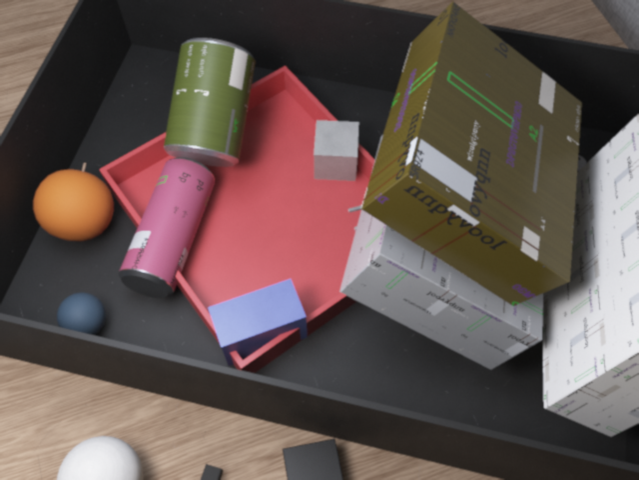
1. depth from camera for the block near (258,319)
23.7 inches.
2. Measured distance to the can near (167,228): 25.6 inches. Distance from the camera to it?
25.6 inches.
